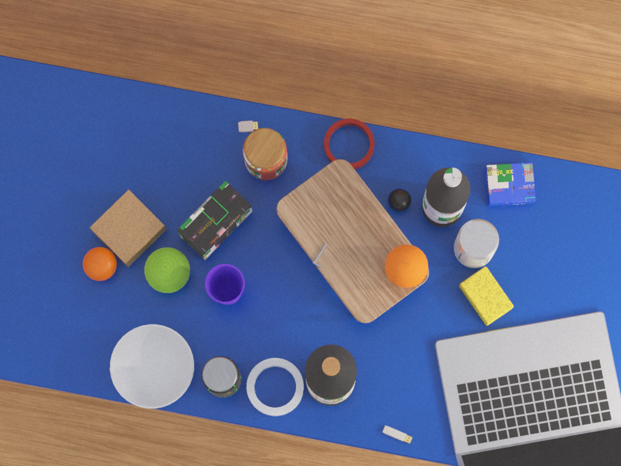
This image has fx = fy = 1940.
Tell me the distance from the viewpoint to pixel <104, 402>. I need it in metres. 4.41
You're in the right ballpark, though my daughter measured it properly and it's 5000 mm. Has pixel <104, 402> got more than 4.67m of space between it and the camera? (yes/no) yes
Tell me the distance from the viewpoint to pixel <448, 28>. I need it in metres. 3.92
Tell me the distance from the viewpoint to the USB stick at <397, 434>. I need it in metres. 3.97
